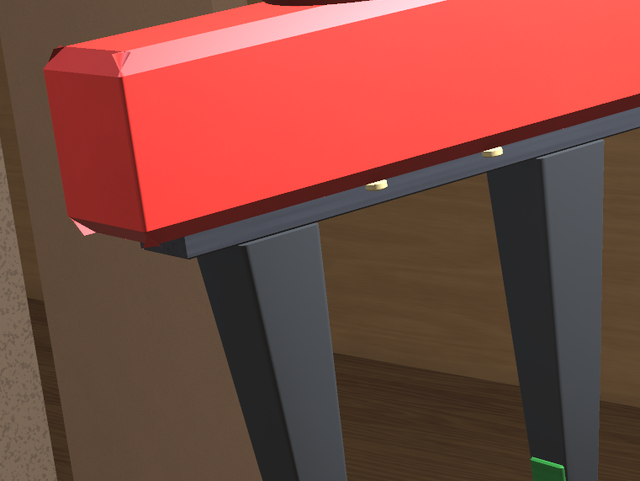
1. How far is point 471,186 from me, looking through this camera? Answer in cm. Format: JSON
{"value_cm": 382.7}
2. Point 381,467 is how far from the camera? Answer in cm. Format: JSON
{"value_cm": 353.8}
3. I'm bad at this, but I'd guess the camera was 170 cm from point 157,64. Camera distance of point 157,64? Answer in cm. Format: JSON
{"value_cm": 48}
